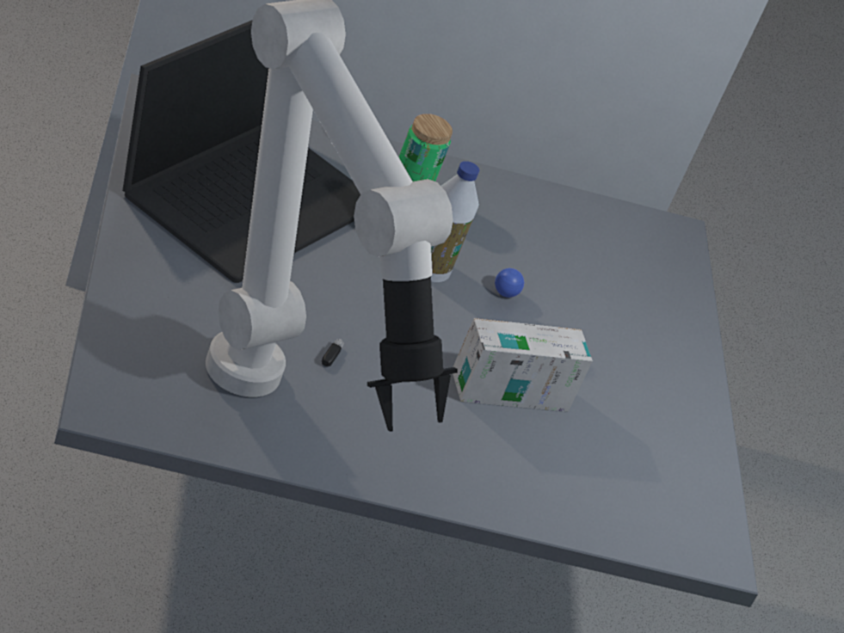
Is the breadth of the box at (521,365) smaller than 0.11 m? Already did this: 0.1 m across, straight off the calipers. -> yep
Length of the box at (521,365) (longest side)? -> around 0.15 m
